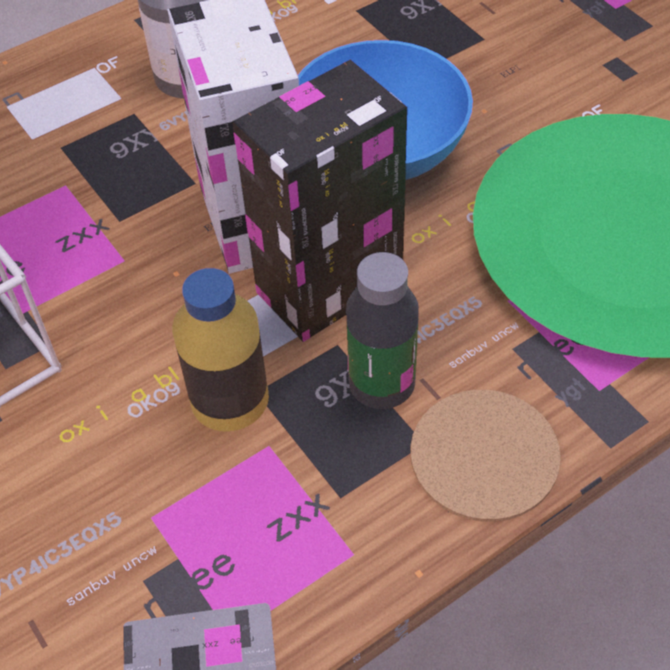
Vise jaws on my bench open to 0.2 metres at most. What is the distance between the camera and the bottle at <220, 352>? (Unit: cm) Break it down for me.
Physical size ≈ 5.1 cm
Opposite edges: (178, 359), (260, 340)
Size in the image = √((260 - 178)² + (359 - 340)²) = 84 px
Focal length ≈ 1120 px
Depth = focal length × physical size / size in the image = 1120 × 5.1 / 84 = 68.0 cm
